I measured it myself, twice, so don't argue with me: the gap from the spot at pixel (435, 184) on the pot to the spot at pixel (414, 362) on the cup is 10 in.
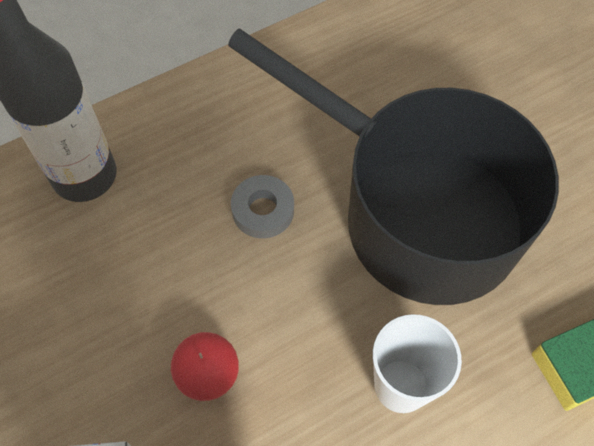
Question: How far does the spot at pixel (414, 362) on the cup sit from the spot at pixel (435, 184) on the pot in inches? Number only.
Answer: 10

